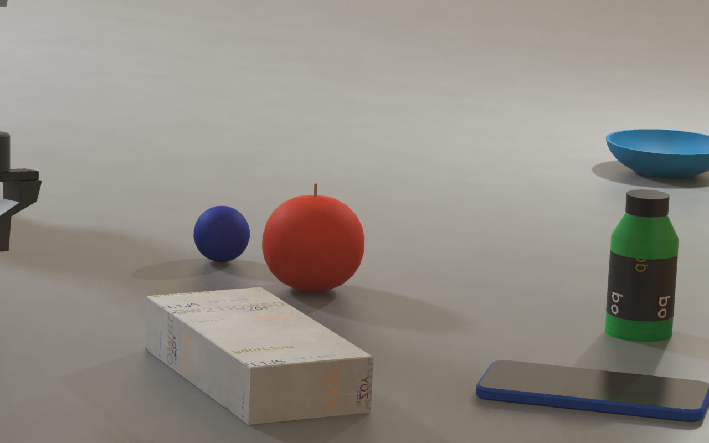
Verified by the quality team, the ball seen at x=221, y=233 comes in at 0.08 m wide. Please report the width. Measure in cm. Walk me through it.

Physical span = 8.0 cm (your figure)
So the width is 8.0 cm.
